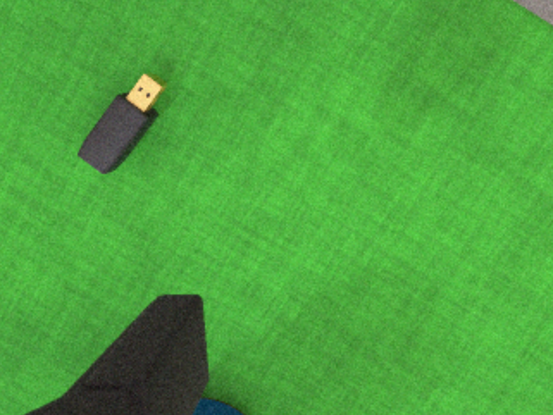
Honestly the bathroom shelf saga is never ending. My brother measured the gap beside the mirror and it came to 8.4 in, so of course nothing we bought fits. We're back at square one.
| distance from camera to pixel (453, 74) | 7 in. |
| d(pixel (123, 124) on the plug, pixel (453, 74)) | 5 in. |
